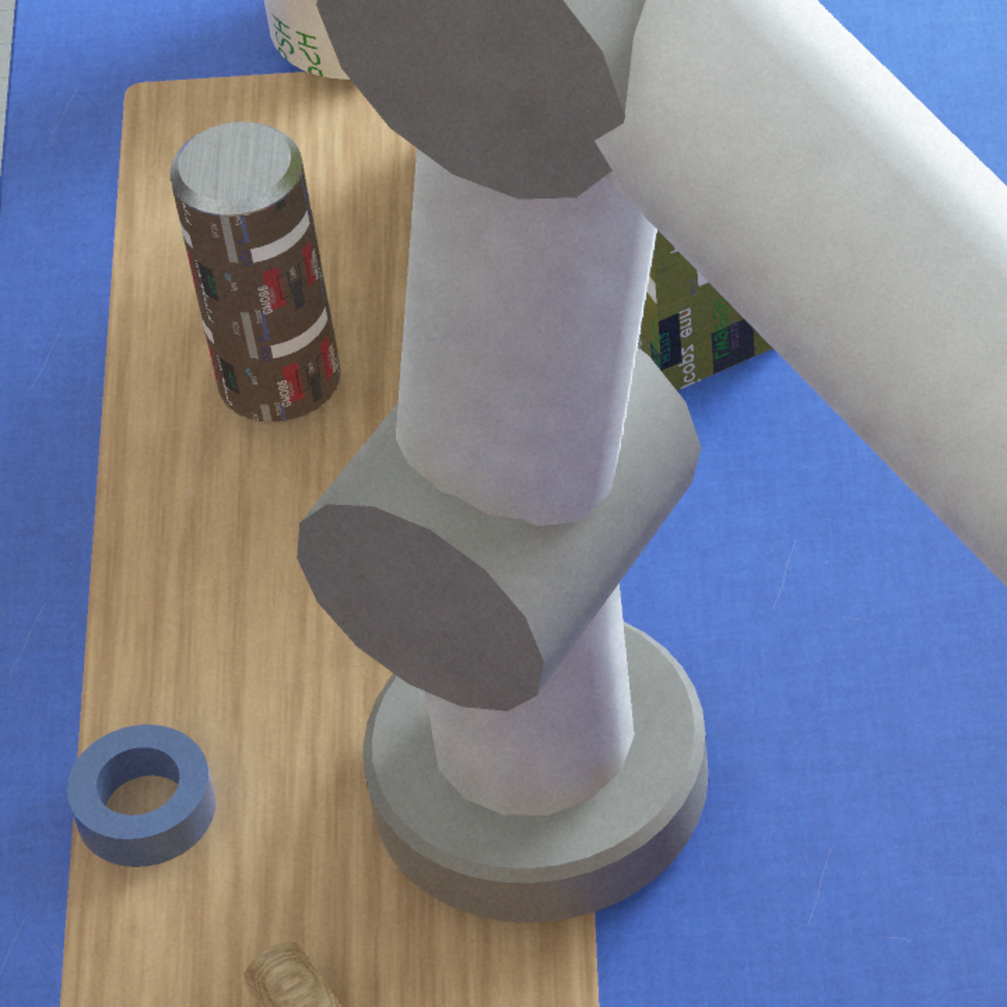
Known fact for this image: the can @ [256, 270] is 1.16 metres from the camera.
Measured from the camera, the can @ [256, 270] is 1.16 metres away.
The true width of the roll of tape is 0.04 metres.
